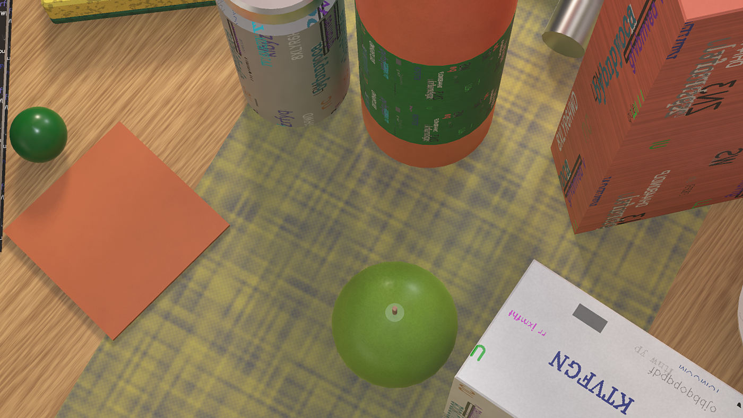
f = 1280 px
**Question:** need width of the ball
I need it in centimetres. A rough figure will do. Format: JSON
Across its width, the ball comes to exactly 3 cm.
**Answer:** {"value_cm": 3}

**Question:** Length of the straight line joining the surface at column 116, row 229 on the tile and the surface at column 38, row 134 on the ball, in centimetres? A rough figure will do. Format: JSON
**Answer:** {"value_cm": 7}

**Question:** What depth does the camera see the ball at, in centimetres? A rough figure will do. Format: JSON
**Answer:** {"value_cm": 69}

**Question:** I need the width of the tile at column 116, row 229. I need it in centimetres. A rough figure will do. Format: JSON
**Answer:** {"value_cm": 9}

